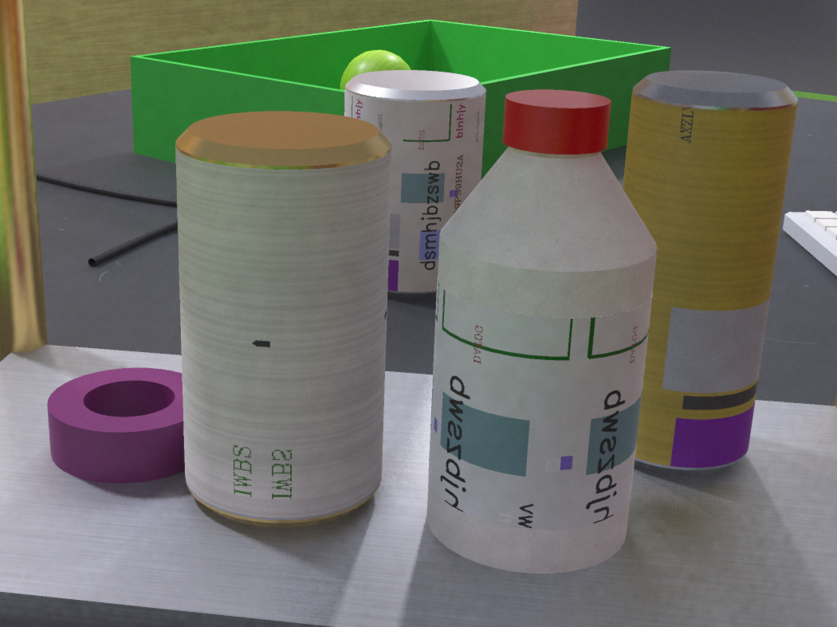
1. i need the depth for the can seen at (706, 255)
40 cm
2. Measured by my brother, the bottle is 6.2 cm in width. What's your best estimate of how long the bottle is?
14.4 cm
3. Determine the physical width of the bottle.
6.2 cm
